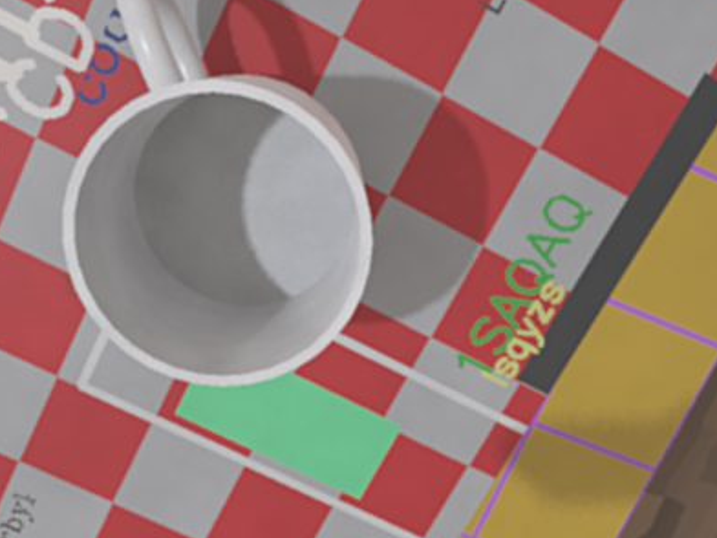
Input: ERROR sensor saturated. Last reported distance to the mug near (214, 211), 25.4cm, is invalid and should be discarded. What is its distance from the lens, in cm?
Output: The mug near (214, 211) sits about 32.7cm away.
